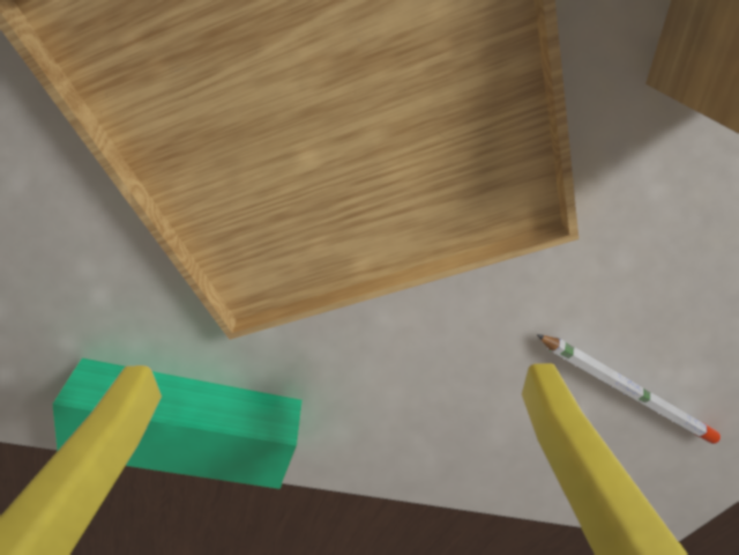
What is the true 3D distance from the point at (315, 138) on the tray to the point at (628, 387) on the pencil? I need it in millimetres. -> Just about 188 millimeters.
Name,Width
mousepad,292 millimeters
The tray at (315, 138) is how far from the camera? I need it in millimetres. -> Maybe 156 millimeters.
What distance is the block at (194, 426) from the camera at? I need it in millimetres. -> It's about 209 millimeters away.
